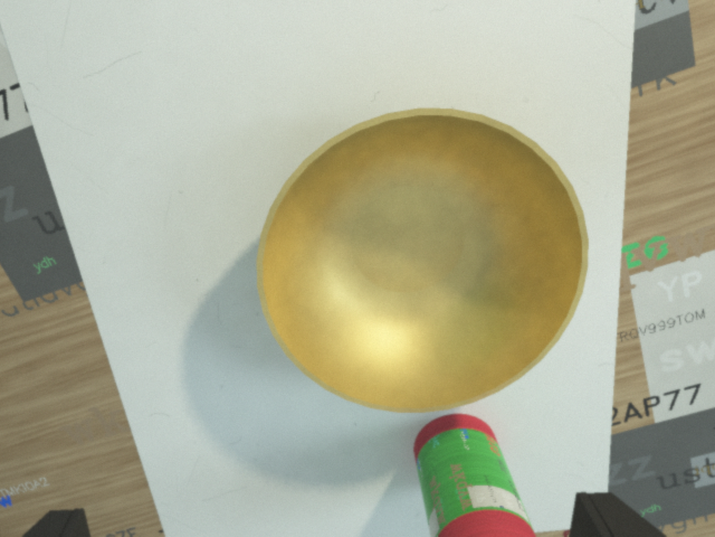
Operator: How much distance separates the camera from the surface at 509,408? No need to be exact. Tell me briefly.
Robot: It's roughly 0.38m from the lens.
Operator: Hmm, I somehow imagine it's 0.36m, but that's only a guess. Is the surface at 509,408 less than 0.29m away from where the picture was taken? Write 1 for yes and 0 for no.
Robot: 0
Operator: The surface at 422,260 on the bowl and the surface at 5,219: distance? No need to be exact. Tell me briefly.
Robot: That's roughly 0.23m.
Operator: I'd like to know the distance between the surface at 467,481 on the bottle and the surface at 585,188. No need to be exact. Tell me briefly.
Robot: My estimate is 0.17m.
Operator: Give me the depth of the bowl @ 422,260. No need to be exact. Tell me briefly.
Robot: It's roughly 0.33m from the lens.
